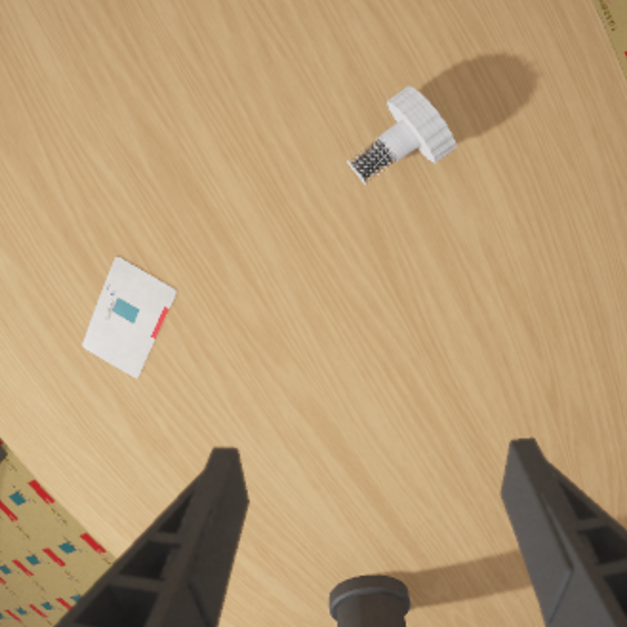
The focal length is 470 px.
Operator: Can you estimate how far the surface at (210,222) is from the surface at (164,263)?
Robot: ~0.046 metres
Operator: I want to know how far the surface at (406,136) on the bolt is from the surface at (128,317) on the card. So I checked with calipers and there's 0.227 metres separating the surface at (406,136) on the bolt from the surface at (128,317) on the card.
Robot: 0.227 metres
